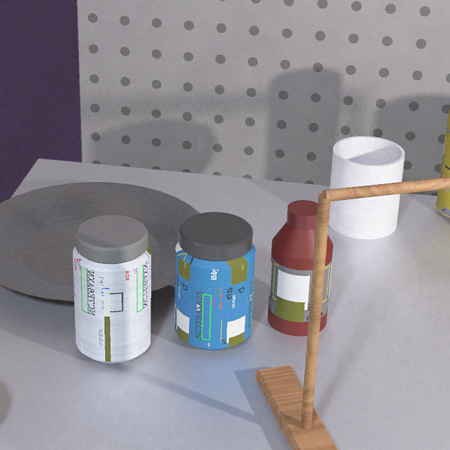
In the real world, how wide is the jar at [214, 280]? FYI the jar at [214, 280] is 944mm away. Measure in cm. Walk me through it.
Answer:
Distance from the camera = 94.4 cm (your figure)
Opposite edges: (175, 280), (254, 281)
Size in the image = √((254 - 175)² + (281 - 280)²) = 79 px
Focal length ≈ 1130 px
Real size = distance from the camera × size in the image / focal length = 94.4 × 79 / 1130 = 6.6 cm
